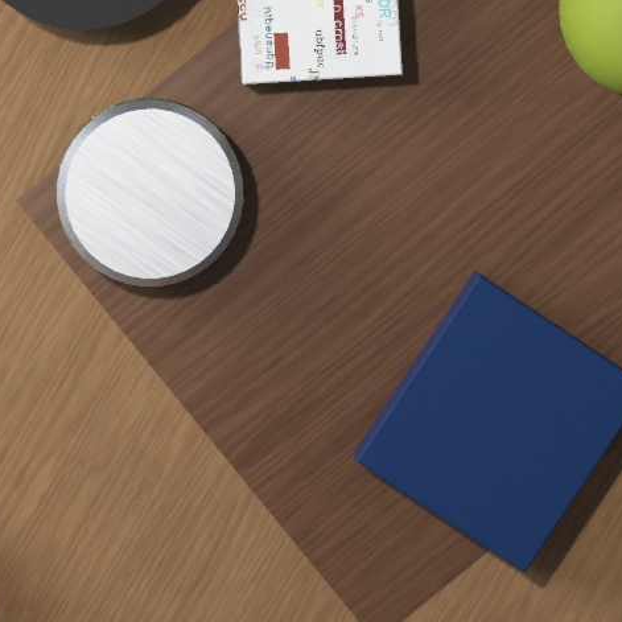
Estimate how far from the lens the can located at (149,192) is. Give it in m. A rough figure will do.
2m

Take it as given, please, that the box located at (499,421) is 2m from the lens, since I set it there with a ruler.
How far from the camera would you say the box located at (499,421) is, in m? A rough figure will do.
2m

